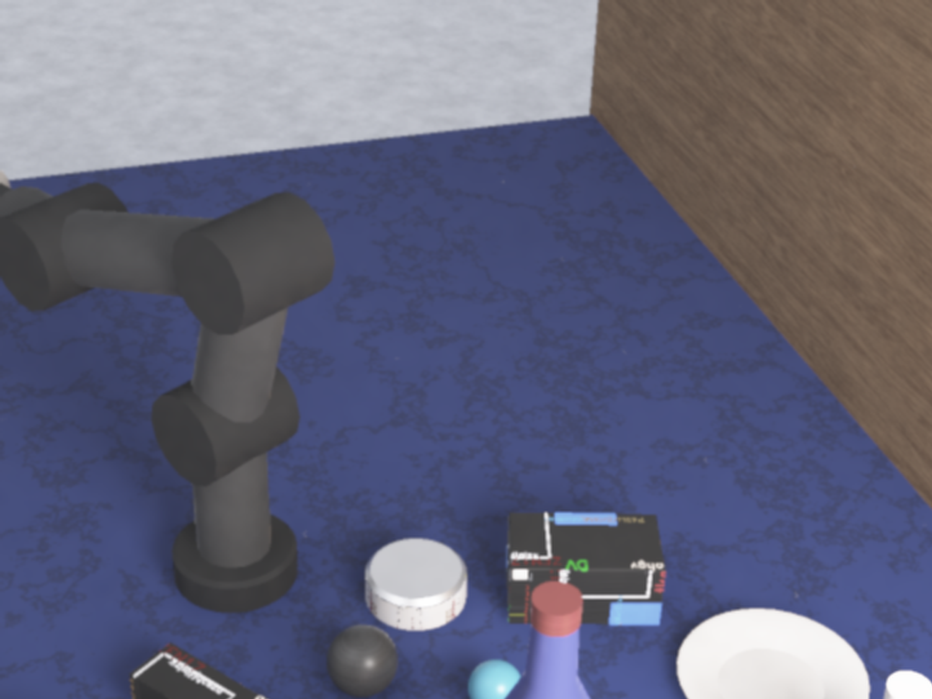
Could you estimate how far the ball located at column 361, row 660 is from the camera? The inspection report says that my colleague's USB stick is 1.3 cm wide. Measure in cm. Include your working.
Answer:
Physical span ≈ 5.5 cm
Opposite edges: (327, 661), (397, 661)
Span in pixels = 397 − 327 = 70 px
Focal length ≈ 1640 px
Distance from the camera = focal length × physical span ÷ span in pixels = 1640 × 5.5 ÷ 70 = 128.9 cm
